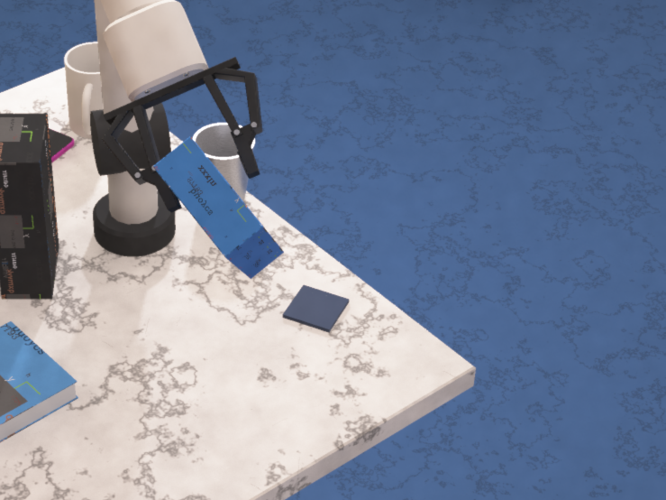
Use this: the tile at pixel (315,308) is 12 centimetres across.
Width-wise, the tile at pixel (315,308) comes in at 12 centimetres.
